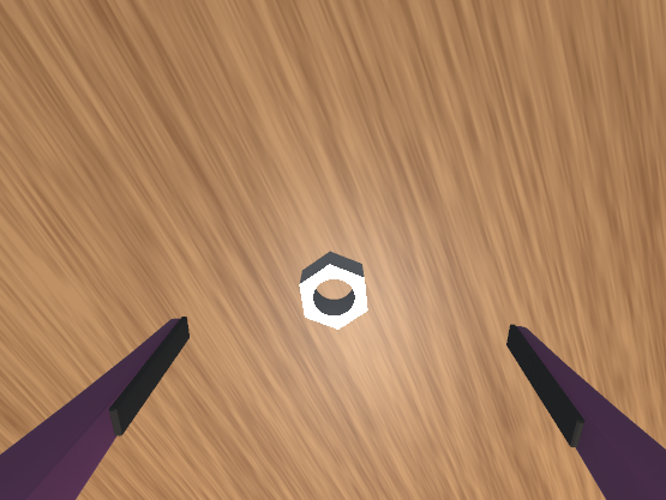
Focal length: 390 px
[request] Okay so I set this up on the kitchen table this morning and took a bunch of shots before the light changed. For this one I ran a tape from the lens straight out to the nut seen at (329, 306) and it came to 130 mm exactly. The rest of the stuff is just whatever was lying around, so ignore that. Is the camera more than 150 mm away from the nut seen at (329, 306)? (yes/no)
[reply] No.
